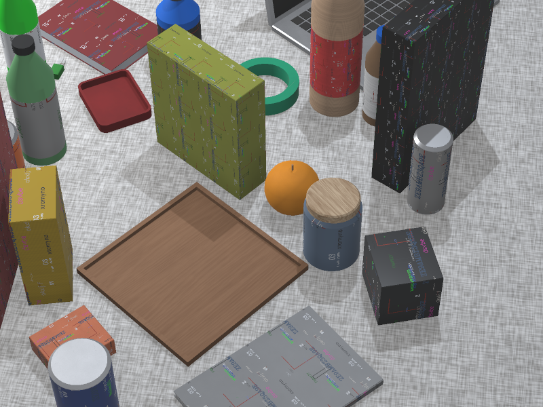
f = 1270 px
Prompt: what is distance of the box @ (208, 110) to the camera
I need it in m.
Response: 1.72 m

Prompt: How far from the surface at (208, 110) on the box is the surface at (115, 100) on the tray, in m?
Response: 0.27 m

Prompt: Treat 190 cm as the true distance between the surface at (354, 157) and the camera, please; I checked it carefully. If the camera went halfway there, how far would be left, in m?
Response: 0.95 m

